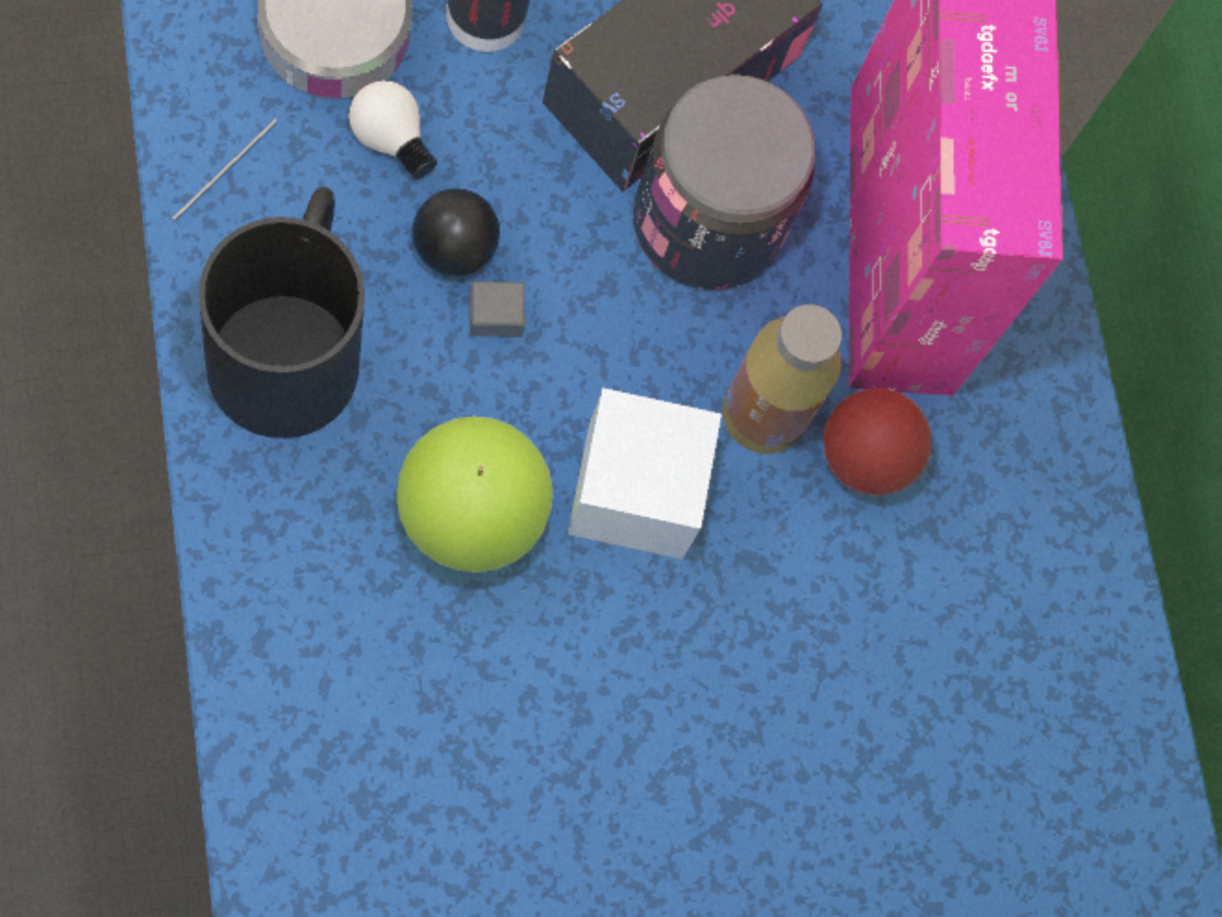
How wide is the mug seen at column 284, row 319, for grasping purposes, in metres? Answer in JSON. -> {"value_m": 0.09}
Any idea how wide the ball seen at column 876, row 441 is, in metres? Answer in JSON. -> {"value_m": 0.05}
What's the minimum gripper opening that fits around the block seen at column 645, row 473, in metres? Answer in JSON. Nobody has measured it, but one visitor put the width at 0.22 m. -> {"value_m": 0.06}
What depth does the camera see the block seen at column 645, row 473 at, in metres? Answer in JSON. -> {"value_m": 1.26}
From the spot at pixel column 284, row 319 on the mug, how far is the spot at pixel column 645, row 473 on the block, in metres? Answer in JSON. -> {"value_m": 0.22}
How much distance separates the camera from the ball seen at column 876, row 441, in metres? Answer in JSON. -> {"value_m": 1.29}
